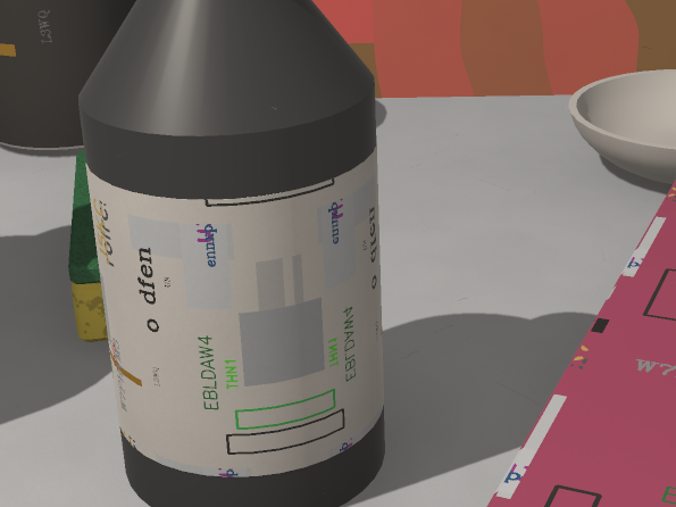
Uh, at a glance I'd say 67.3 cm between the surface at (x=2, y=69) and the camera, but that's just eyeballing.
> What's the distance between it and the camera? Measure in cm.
53
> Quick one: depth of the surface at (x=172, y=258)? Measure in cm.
27.9
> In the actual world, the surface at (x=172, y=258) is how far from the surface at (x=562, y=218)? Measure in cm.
21.9
